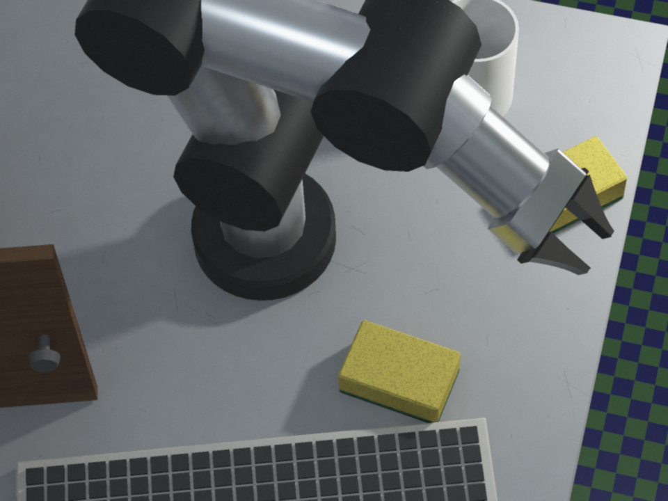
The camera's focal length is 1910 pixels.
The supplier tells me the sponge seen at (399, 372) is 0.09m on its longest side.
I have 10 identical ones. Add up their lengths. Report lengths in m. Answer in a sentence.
That comes to 0.9m.
